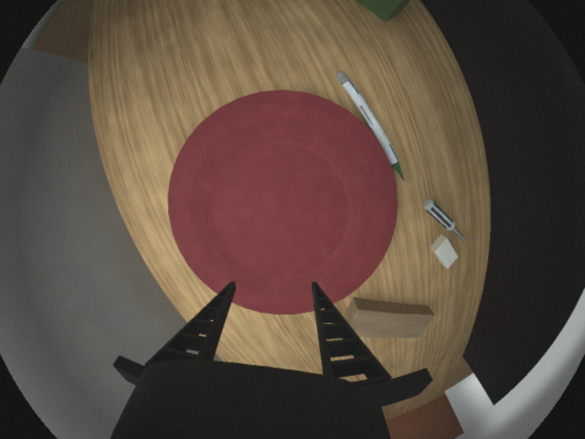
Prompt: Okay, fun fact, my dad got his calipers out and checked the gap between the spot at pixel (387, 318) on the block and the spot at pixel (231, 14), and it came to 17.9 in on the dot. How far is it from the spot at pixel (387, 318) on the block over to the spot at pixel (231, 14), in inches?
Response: No need to estimate: it's 17.9 in.

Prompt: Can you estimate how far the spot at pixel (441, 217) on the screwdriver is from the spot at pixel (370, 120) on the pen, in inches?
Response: Straight line: 5.9 in.

